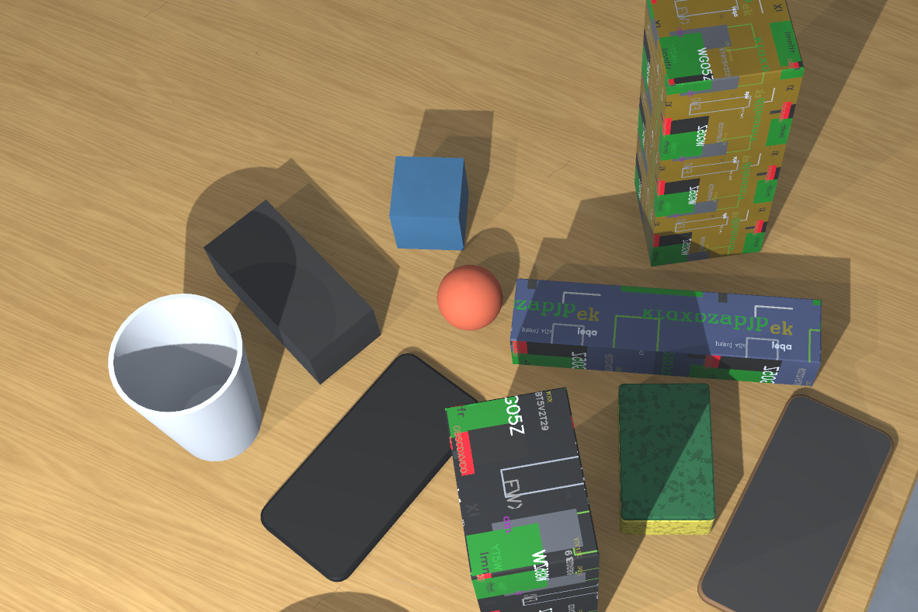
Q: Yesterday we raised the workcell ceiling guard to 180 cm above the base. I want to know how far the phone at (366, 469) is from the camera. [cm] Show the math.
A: Actual span ≈ 7.0 cm
Edge pixels: (331, 431), (413, 500)
Span in pixels = √((413 - 331)² + (500 - 431)²) = 107 px
Focal length ≈ 1410 px
Depth = focal length × actual span / span in pixels = 1410 × 7.0 / 107 = 92.2 cm
